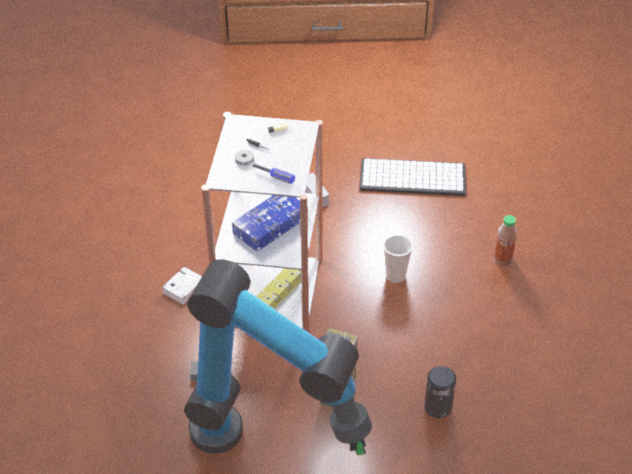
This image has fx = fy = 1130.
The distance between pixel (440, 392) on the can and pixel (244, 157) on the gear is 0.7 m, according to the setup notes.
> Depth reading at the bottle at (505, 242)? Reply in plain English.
The bottle at (505, 242) sits 2.94 m from the camera.
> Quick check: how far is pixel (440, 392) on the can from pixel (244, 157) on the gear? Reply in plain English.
The 3D distance between pixel (440, 392) on the can and pixel (244, 157) on the gear comes to 0.7 m.
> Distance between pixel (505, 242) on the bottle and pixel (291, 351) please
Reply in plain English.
The segment joining pixel (505, 242) on the bottle and pixel (291, 351) has a length of 0.89 m.
